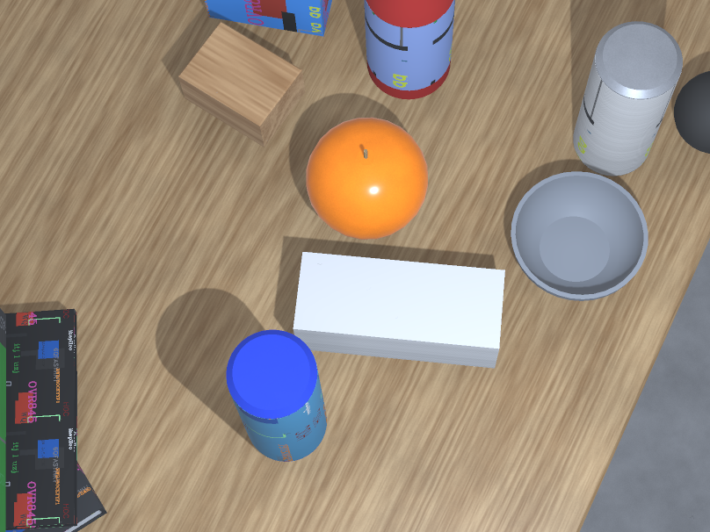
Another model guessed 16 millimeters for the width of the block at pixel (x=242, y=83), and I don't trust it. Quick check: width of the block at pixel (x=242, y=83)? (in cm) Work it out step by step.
Depth ≈ 106.0 cm
Endpoints: (195, 54), (289, 112)
Size in the image = √((289 − 195)² + (112 − 54)²) = 110 px
Focal length ≈ 1520 px
True size = depth × size in the image / focal length = 106.0 × 110 / 1520 = 7.7 cm
